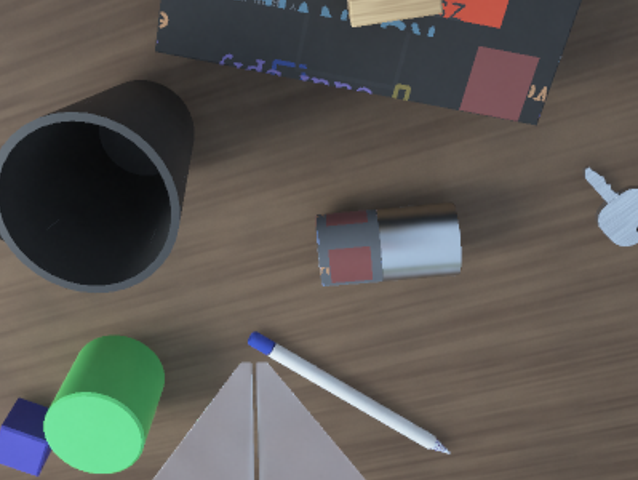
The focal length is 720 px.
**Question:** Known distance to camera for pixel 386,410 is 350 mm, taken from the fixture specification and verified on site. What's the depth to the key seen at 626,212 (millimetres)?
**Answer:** 309

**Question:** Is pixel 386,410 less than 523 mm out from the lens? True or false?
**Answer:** true

